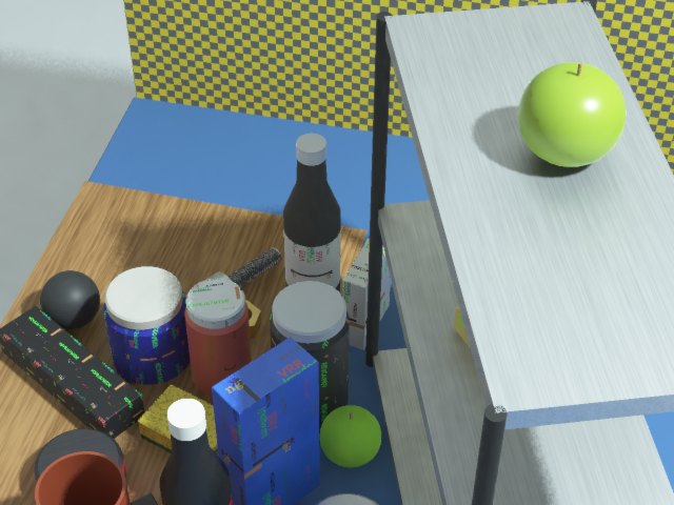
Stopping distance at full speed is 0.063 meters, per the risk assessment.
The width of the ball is 0.06 meters.
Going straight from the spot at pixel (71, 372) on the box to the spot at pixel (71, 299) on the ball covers 0.09 meters.
